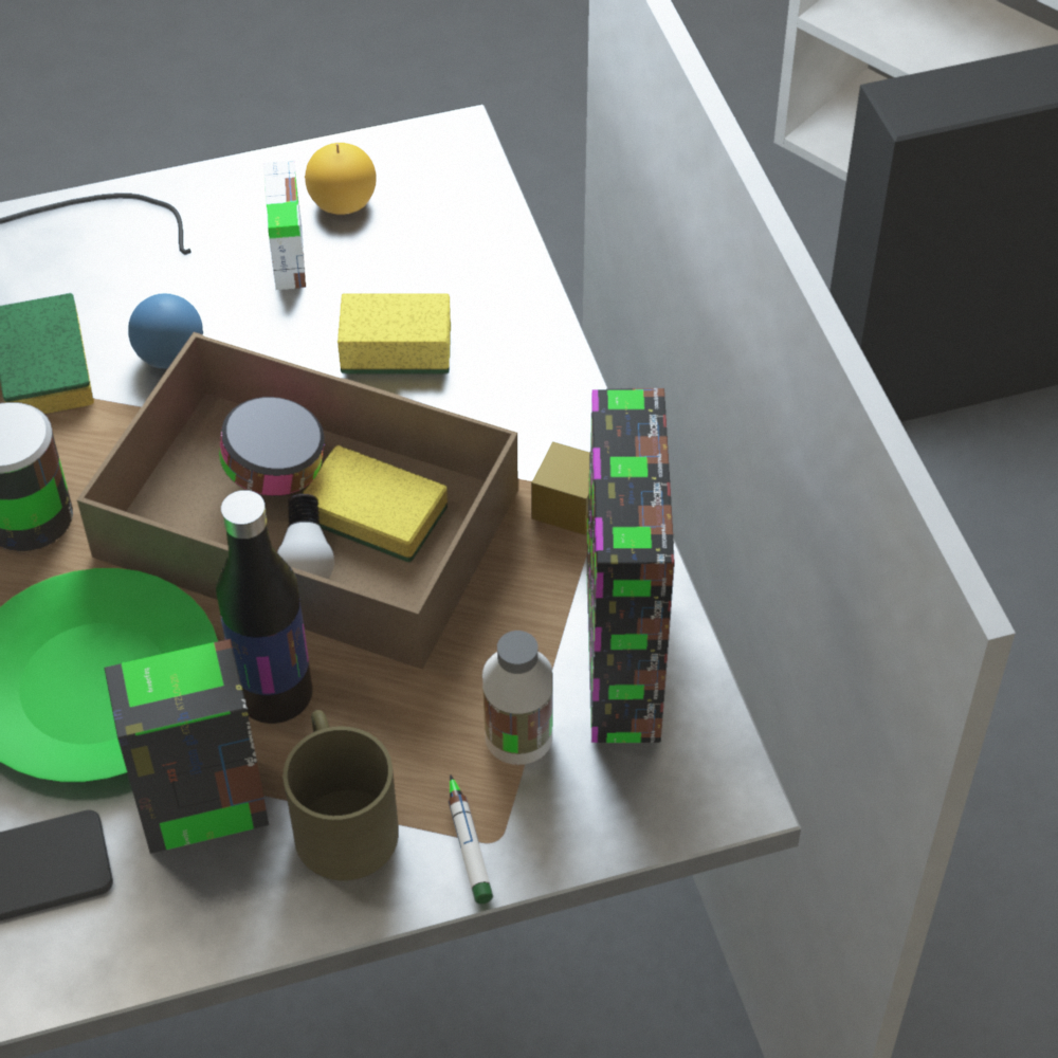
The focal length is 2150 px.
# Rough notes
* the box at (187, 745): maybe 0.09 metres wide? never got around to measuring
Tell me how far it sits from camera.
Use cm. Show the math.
Actual span ≈ 9.0 cm
Edges: (123, 761), (250, 732)
Span in the image = √((250 - 123)² + (761 - 732)²) = 130 px
Distance from the camera = focal length · actual span / span in the image = 2150 · 9.0 / 130 = 148.8 cm
